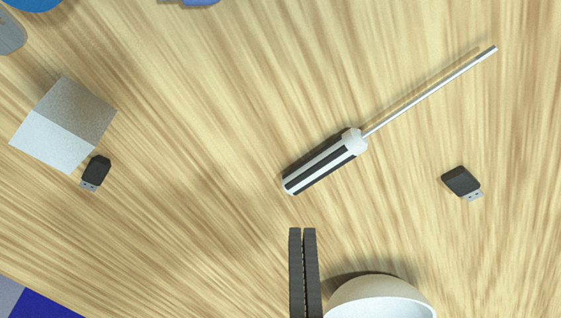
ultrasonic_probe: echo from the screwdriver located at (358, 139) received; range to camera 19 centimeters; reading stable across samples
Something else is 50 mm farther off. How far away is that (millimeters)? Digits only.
240
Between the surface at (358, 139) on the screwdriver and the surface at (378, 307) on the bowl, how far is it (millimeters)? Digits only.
234
